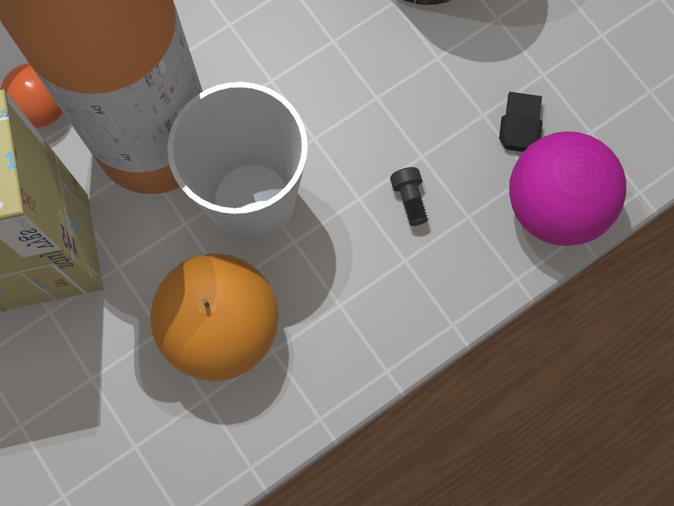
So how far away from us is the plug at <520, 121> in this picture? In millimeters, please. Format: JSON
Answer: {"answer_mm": 604}
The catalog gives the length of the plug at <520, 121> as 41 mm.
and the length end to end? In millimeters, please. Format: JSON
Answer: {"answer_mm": 41}
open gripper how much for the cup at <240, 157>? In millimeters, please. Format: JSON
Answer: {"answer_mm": 88}
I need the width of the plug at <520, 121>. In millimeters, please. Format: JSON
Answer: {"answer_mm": 28}
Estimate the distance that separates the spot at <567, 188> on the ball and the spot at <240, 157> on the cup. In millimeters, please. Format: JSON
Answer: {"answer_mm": 214}
